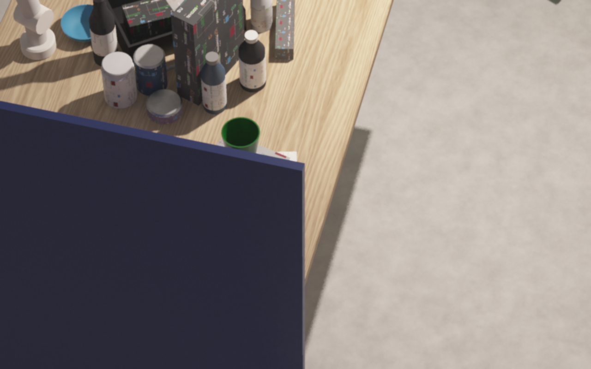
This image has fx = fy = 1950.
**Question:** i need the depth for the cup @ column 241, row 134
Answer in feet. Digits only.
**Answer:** 14.3

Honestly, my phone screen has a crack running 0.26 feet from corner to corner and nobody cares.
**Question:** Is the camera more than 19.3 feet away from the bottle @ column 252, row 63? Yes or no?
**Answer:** No.

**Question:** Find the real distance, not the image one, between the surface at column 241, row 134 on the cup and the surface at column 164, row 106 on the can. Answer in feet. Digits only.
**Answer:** 0.9

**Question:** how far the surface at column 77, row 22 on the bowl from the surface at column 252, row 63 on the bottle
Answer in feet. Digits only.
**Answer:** 1.6

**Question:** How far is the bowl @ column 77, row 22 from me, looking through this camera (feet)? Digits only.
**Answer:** 15.6

